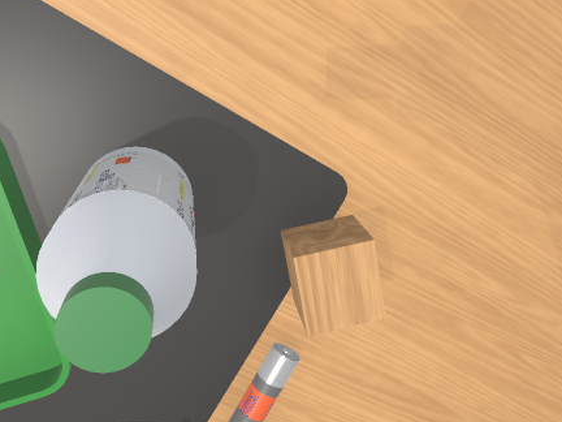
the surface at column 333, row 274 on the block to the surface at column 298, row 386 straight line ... 10.6cm
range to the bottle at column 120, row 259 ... 23.3cm
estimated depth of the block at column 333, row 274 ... 34.4cm
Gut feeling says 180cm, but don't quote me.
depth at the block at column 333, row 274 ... 34.4cm
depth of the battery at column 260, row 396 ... 39.3cm
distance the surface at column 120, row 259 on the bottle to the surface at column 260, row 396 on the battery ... 19.1cm
